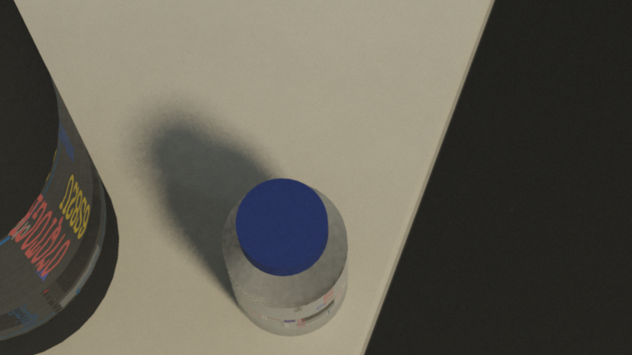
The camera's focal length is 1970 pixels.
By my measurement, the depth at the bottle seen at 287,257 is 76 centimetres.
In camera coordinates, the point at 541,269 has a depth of 185 centimetres.
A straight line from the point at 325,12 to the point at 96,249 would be 17 centimetres long.
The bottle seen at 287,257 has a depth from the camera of 76 centimetres.
